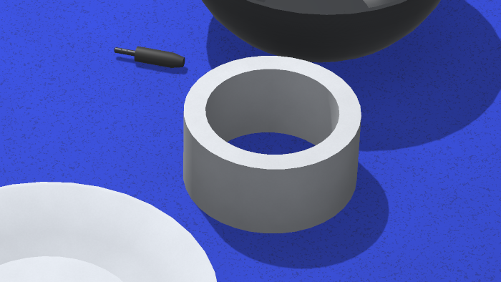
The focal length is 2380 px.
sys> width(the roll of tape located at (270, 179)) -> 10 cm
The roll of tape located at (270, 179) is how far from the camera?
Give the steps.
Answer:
True span = 10.0 cm (from the question)
Edges: (183, 142), (358, 146)
Span in the image = √((358 - 183)² + (146 - 142)²) = 175 px
Depth = focal length · true span / span in the image = 2380 · 10.0 / 175 = 136.0 cm
